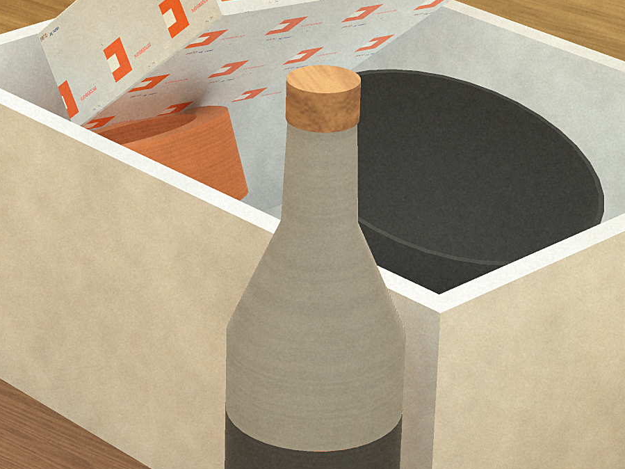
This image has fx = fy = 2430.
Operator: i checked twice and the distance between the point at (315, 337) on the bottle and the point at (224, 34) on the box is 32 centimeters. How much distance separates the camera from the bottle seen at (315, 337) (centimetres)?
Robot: 100.6 centimeters
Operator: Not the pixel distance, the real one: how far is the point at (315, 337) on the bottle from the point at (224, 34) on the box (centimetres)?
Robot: 32 centimeters
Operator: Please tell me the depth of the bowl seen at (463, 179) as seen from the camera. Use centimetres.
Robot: 129.9 centimeters
